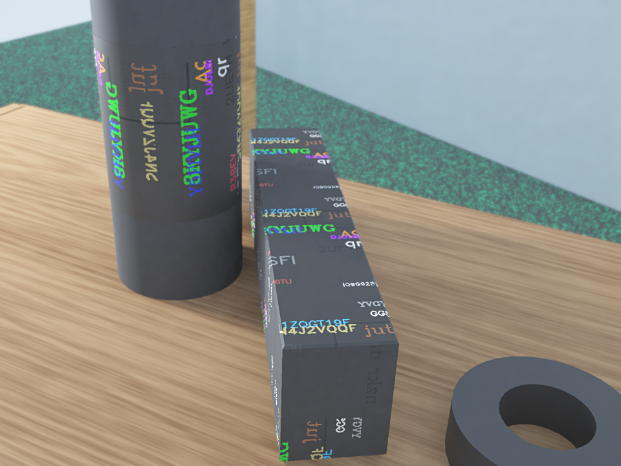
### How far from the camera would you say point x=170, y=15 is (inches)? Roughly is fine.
11

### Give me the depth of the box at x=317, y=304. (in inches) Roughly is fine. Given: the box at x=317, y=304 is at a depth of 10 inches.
10

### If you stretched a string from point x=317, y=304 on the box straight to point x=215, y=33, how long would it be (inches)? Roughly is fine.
5

